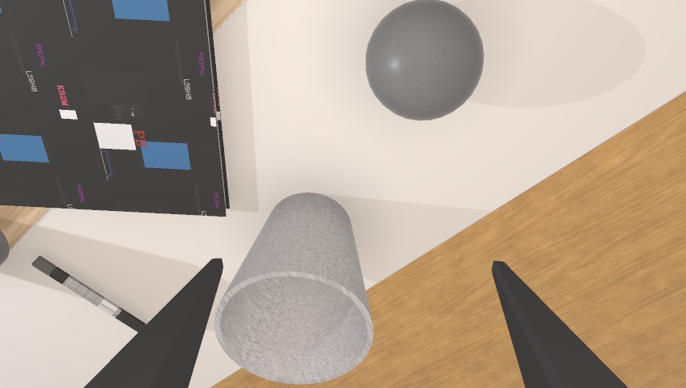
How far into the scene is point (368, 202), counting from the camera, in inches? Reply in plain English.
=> The distance between the lens and point (368, 202) is 11.9 inches.
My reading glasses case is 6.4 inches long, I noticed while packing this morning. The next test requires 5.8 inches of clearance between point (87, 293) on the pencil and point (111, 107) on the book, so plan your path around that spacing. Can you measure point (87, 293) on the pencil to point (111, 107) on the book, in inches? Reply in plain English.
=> Taking depth into account, point (87, 293) on the pencil and point (111, 107) on the book are 6.2 inches apart.
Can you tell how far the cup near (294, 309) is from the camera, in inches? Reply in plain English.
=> In camera coordinates, the cup near (294, 309) has a depth of 11.4 inches.
